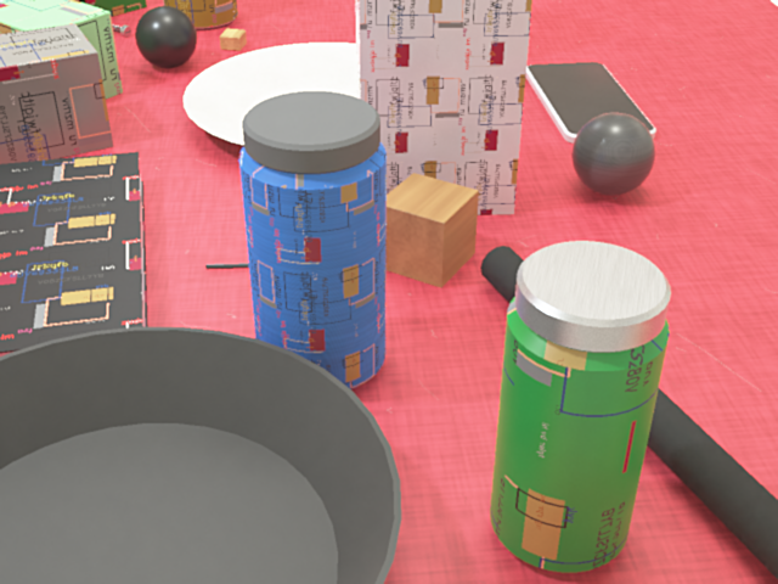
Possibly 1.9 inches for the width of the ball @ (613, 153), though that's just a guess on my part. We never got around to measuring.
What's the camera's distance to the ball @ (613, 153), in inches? 26.1 inches
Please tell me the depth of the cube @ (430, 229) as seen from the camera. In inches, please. 23 inches
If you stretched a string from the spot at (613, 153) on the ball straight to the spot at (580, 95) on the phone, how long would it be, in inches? 7.2 inches
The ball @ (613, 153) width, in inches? 2.2 inches
